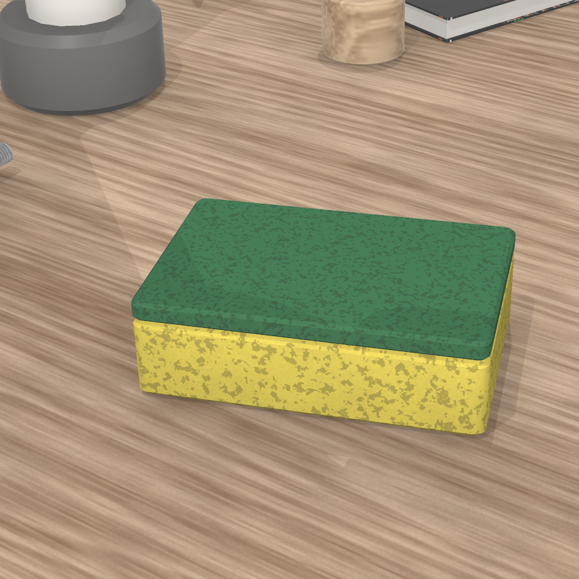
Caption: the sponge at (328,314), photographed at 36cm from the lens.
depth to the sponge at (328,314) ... 36cm.
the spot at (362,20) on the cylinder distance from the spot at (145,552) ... 32cm.
